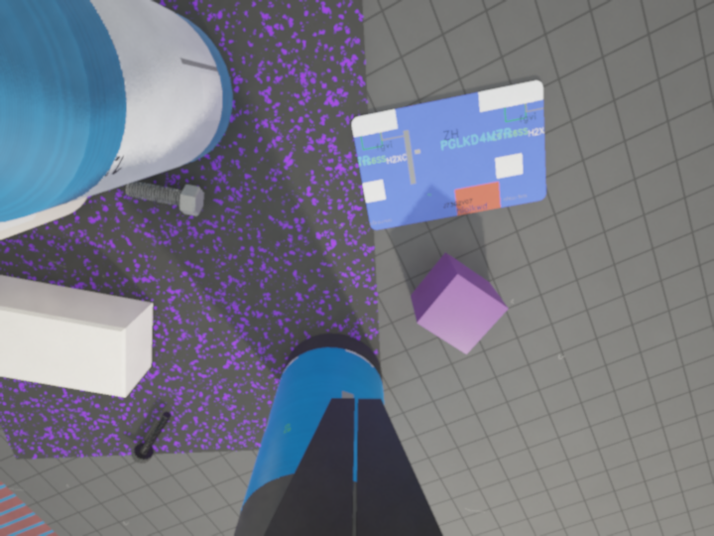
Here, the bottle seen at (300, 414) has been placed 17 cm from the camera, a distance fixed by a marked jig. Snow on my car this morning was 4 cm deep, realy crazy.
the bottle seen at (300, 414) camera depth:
17 cm
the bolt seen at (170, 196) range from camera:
19 cm
